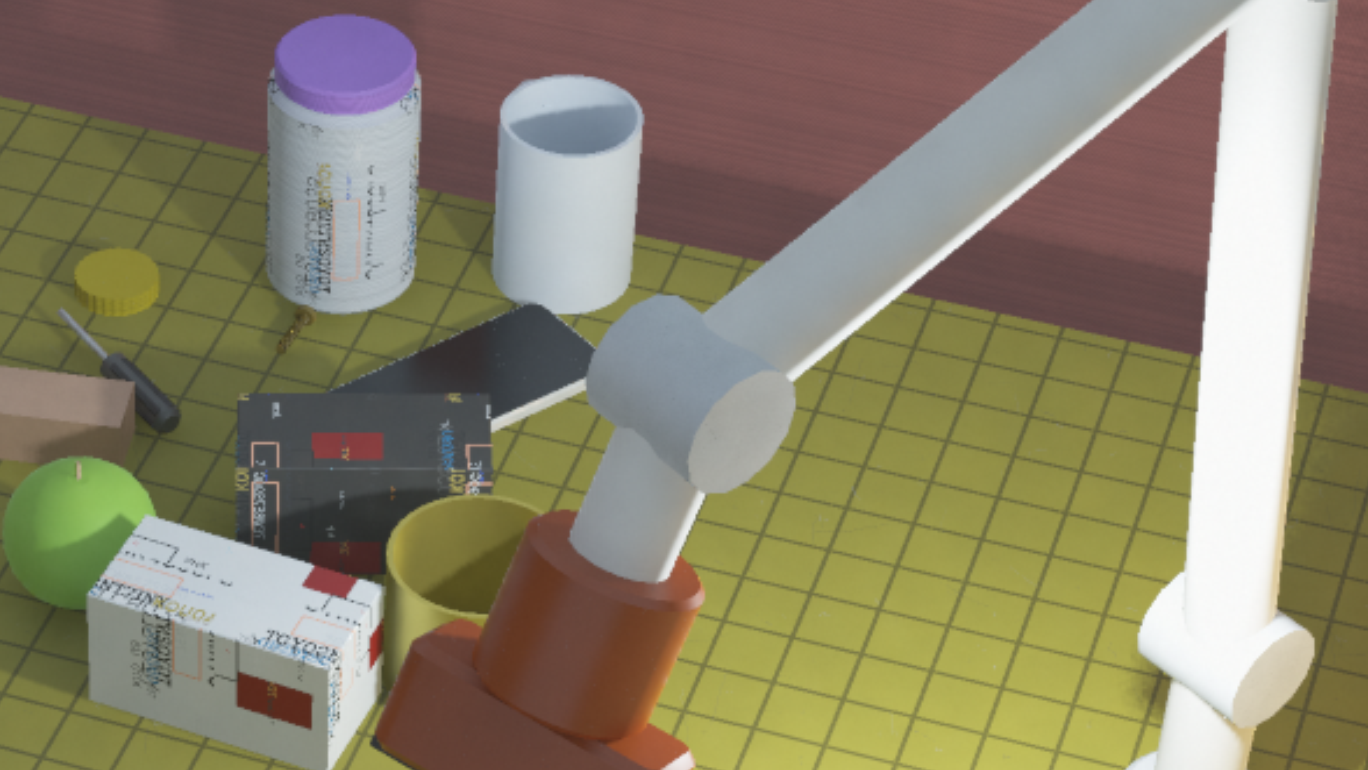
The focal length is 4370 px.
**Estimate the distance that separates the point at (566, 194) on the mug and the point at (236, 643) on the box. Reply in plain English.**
Around 0.39 m.

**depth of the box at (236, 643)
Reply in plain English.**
Its depth is about 2.1 m.

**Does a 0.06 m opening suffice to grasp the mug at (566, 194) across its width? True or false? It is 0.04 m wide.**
true

